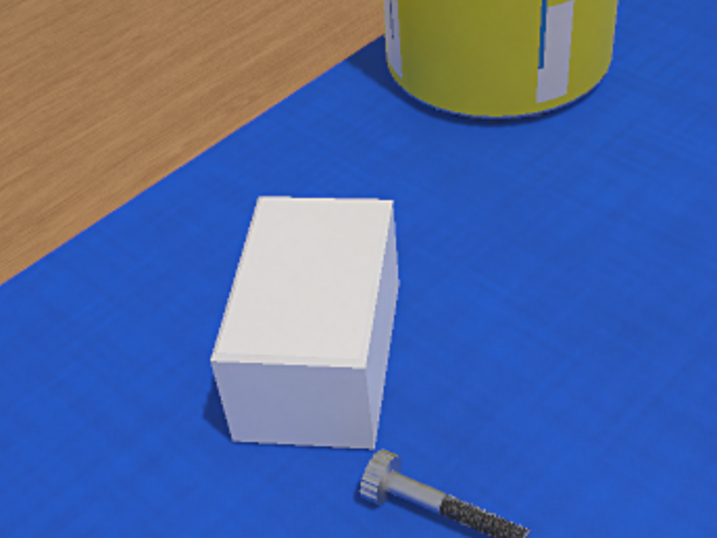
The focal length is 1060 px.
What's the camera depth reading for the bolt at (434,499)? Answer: Close to 228 millimeters.
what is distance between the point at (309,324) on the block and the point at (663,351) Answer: I'd say 92 millimeters.
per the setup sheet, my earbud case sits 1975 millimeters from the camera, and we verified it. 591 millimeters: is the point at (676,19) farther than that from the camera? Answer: No.
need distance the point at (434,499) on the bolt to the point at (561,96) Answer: Roughly 152 millimeters in a straight line.
